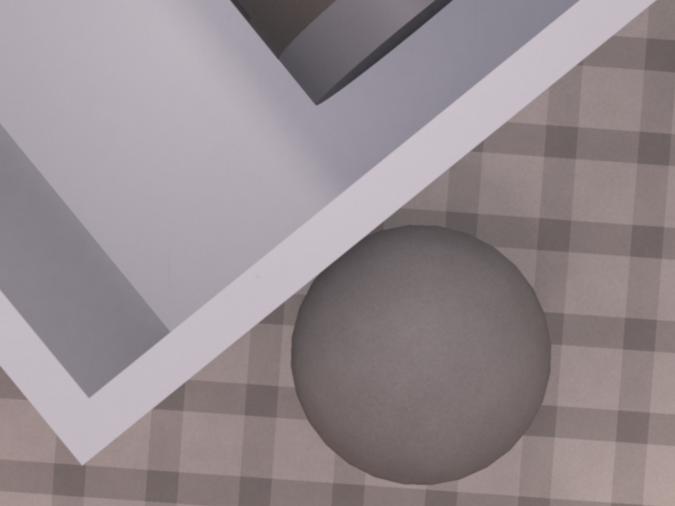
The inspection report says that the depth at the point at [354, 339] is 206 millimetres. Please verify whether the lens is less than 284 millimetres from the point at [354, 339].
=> Yep
